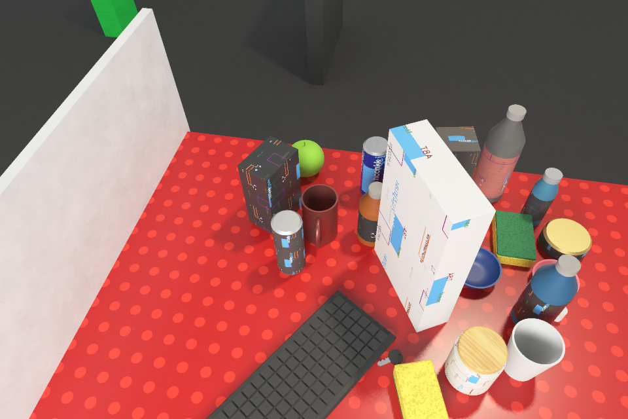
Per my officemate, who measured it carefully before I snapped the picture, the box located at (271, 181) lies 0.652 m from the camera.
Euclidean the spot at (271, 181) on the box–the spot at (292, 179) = 0.057 m
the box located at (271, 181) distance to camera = 0.652 m
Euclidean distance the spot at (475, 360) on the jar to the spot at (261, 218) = 0.364 m
